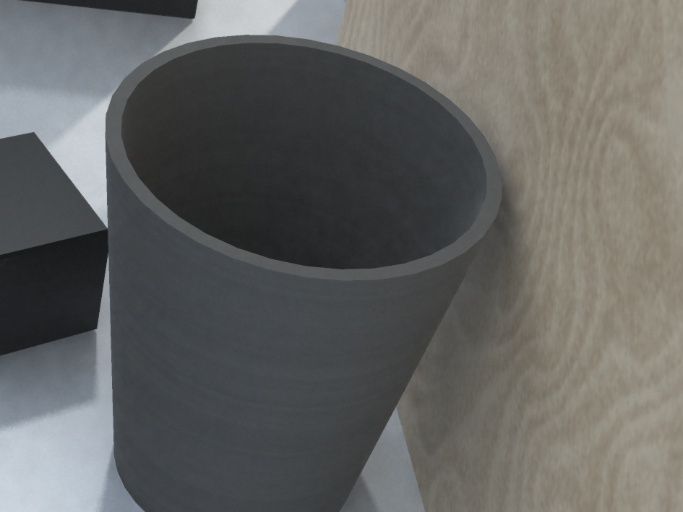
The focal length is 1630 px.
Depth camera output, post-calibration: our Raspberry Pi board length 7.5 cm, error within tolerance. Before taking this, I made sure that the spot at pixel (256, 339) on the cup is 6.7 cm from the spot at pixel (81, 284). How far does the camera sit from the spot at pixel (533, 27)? 23.1 cm
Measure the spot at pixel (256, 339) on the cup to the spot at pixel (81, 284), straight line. 6.7 cm
